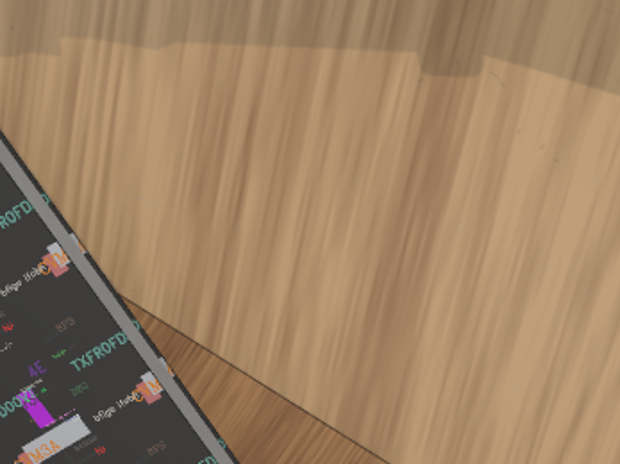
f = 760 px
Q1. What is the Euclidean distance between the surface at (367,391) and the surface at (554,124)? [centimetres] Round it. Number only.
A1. 11

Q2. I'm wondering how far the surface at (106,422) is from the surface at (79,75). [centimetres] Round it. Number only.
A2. 12

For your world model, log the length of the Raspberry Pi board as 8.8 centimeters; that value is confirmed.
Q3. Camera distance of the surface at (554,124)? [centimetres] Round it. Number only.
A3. 24

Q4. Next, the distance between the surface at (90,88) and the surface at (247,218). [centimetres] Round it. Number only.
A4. 7

